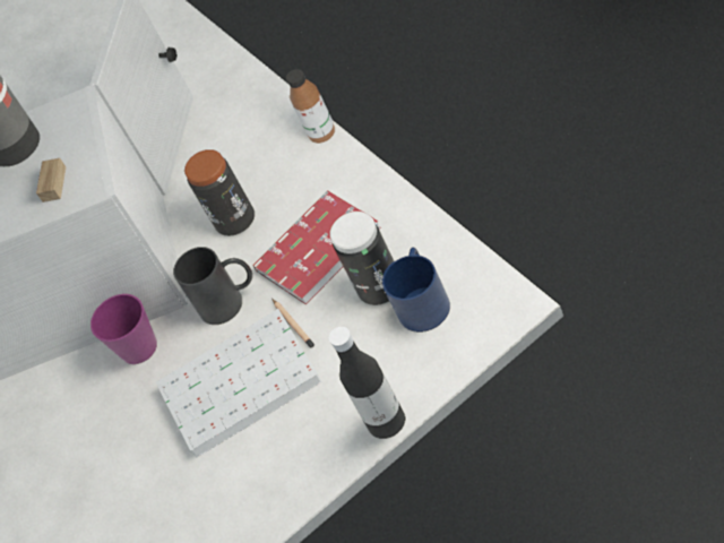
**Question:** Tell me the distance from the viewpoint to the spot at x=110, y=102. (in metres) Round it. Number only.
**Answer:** 2.7

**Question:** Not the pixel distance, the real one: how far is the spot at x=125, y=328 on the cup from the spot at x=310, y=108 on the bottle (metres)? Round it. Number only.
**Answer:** 0.5

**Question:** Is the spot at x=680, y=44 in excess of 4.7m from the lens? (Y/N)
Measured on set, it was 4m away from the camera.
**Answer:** N.

